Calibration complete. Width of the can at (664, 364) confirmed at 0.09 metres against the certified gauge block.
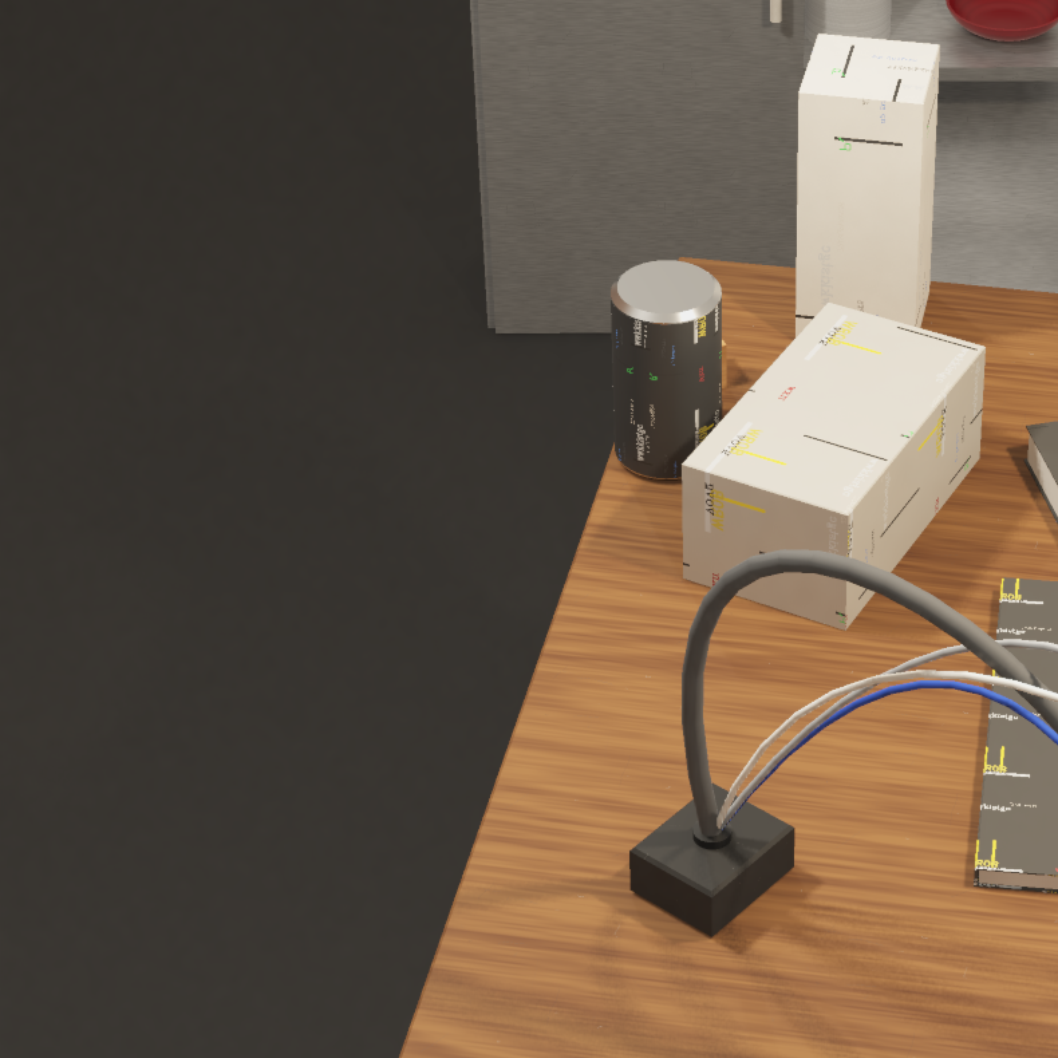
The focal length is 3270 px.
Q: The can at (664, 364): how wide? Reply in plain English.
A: 0.09 metres wide.
